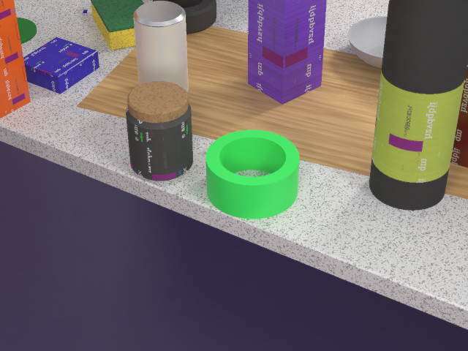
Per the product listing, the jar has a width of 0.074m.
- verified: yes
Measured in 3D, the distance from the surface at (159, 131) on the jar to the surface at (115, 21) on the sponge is 0.347m.
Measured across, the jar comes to 0.074m.
